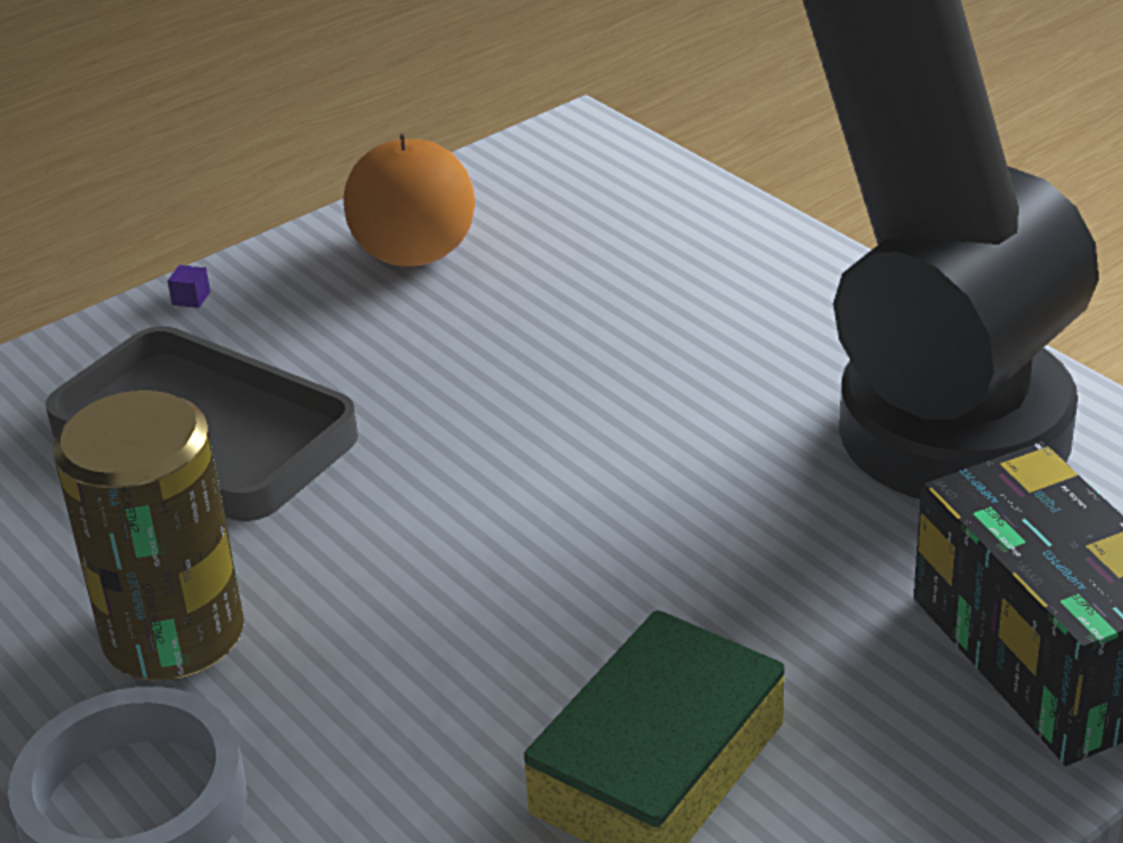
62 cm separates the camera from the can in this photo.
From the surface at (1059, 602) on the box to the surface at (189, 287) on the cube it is 40 cm.
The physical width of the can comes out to 5 cm.
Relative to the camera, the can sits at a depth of 62 cm.
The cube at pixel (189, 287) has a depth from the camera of 83 cm.
